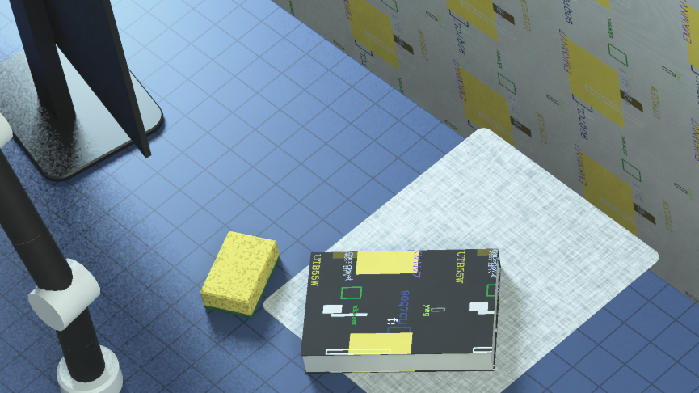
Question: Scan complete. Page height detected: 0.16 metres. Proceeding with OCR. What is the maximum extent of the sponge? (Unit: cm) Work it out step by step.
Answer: Depth ≈ 435.0 cm
Opposite edges: (223, 312), (257, 237)
Size in pixels = √((257 − 223)² + (312 − 237)²) = 82 px
Focal length ≈ 3680 px
Real size = depth × size in pixels / focal length = 435.0 × 82 / 3680 = 9.7 cm
